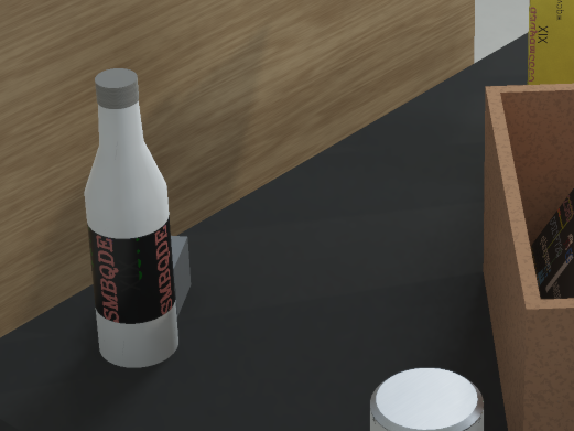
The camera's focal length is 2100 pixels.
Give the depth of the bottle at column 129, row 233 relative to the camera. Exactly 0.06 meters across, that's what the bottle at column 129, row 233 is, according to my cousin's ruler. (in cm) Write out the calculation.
Real span ~ 6.0 cm (given)
Edges: (87, 221), (169, 214)
Span in pixels = sqrt((169 - 87)**2 + (221 - 214)**2) = 82 px
Distance from the camera = focal length * real span / span in pixels = 2100 * 6.0 / 82 = 153.7 cm
